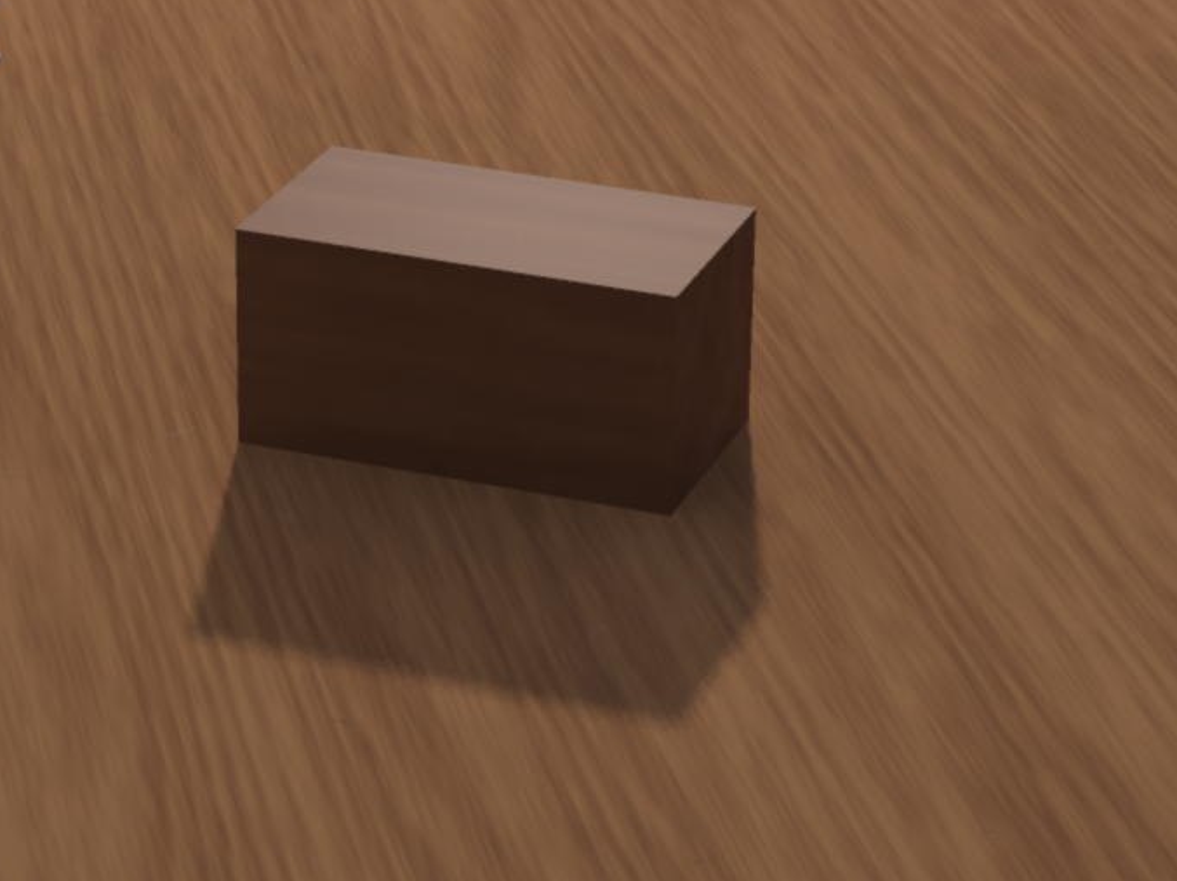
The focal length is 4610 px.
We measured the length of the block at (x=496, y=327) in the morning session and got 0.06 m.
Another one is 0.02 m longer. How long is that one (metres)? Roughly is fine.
0.08 m
